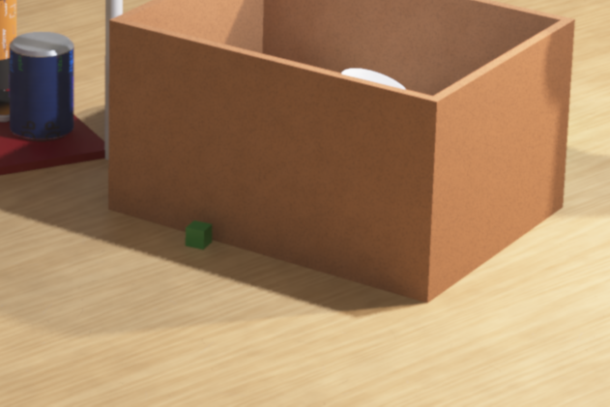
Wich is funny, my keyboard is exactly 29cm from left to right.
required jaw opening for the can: 7cm
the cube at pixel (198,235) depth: 297cm
